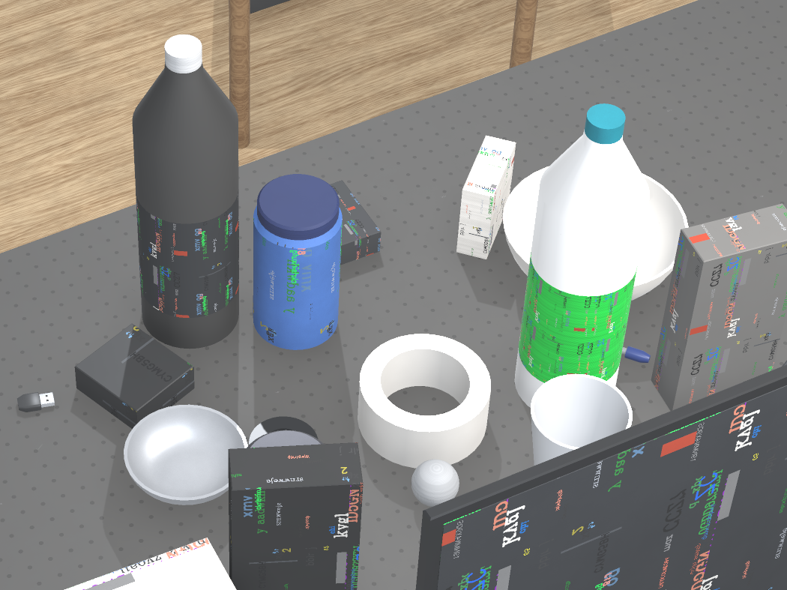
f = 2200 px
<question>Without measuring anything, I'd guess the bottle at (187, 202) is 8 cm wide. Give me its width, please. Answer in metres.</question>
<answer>~0.09 m</answer>
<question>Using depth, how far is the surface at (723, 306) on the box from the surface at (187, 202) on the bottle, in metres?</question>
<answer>~0.45 m</answer>
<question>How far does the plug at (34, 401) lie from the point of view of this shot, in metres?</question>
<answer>~1.91 m</answer>
